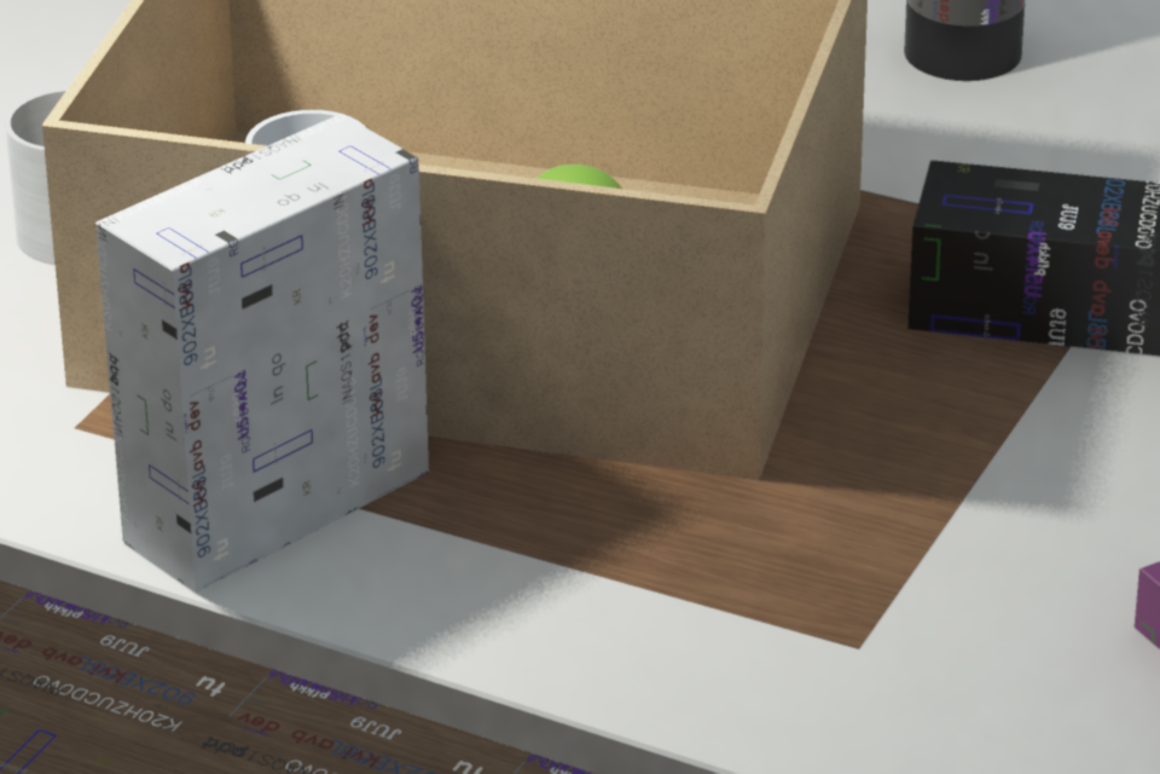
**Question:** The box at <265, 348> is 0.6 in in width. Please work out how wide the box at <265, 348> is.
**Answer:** Roughly 0.6 feet. The 0.6 in figure must have the wrong number or unit.

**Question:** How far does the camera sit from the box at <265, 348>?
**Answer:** 6.8 feet

